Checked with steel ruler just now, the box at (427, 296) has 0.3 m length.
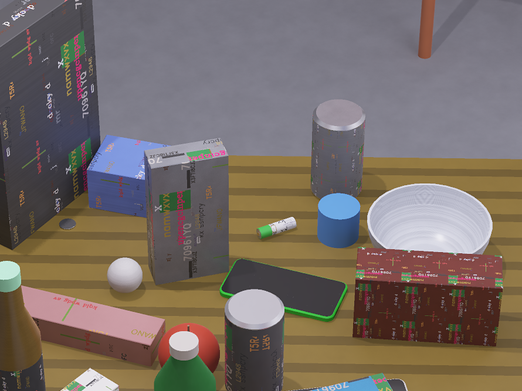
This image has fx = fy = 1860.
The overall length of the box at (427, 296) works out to 0.3 m.
